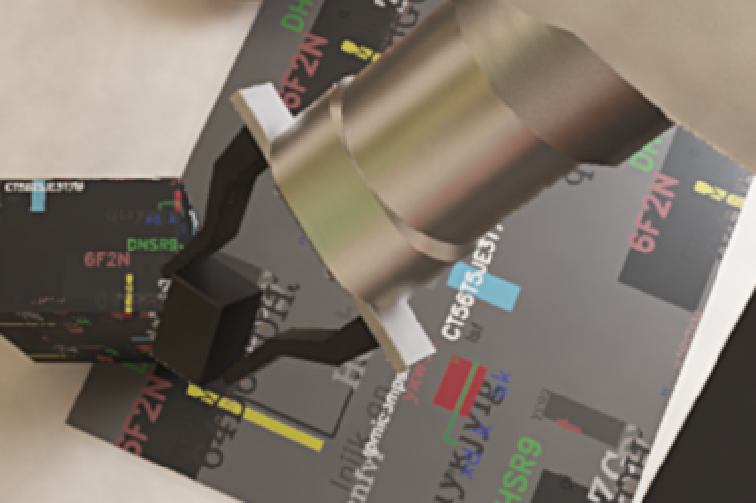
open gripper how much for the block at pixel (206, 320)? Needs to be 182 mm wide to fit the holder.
35 mm

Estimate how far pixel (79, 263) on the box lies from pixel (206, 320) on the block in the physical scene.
199 mm

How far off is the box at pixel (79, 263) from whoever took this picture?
850 mm

